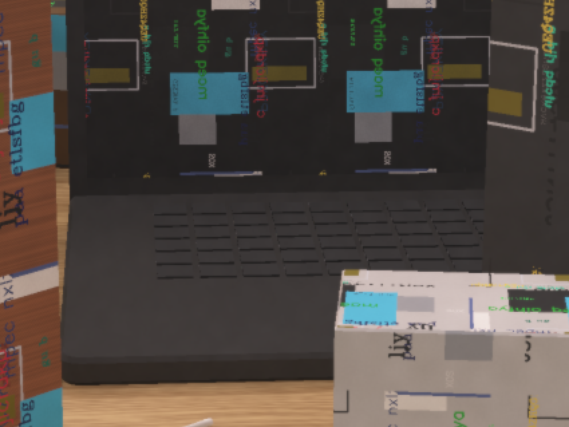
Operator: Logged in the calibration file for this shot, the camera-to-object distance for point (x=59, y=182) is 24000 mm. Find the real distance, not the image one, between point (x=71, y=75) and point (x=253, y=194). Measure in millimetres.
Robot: They're about 108 mm apart.
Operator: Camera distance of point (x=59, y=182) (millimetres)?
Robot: I think there's been a mix-up: it looks like 1118 mm, not 24000 mm.
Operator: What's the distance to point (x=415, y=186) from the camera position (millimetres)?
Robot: 1064 mm, roughly.
